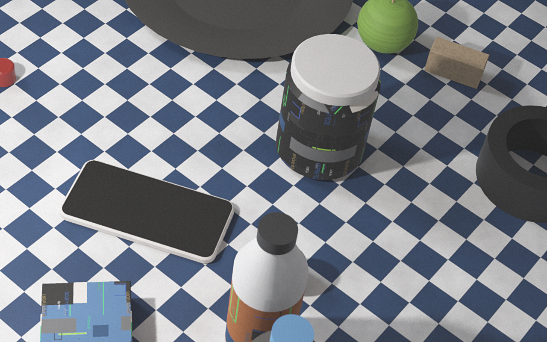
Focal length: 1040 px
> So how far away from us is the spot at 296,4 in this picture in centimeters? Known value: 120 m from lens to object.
It looks closer to 117.7 centimetres, so I'd double-check that 120 m.
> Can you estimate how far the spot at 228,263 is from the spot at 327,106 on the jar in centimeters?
I get 16.9 centimetres.
